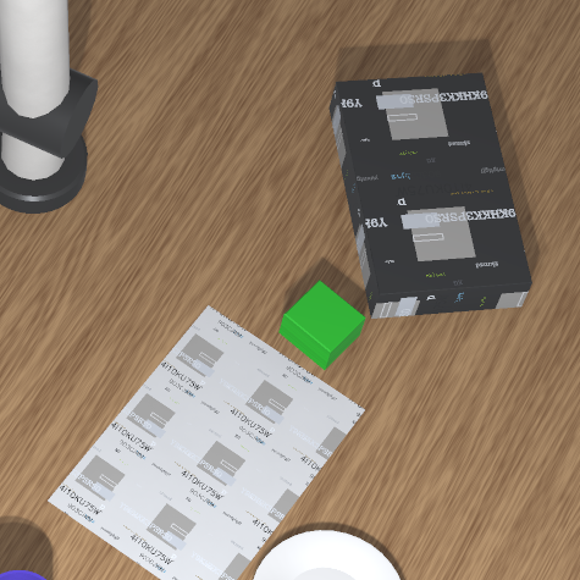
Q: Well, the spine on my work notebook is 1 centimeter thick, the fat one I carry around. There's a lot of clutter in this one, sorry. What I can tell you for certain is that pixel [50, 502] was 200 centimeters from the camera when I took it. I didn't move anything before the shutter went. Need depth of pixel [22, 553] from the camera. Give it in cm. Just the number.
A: 197
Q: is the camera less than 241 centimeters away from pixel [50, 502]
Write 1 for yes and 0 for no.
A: 1
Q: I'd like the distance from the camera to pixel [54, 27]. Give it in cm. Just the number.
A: 188
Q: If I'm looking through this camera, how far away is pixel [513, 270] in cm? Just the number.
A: 212
